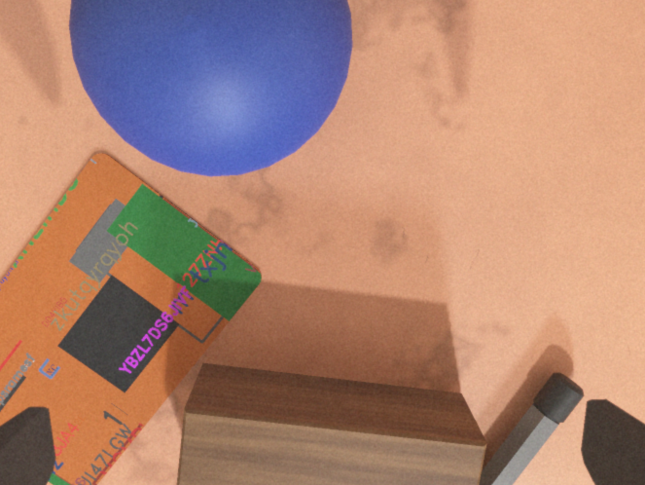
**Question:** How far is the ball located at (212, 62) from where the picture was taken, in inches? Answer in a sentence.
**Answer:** The depth at the ball located at (212, 62) is 4.4 in.

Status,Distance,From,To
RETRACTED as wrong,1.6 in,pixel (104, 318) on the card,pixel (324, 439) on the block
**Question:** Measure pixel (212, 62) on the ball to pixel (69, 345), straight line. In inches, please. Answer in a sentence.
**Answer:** In the real scene, pixel (212, 62) on the ball and pixel (69, 345) are separated by 4 in, point to point.

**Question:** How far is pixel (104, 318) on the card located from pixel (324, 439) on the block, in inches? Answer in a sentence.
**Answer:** A string stretched from pixel (104, 318) on the card to pixel (324, 439) on the block would measure 2.7 in.

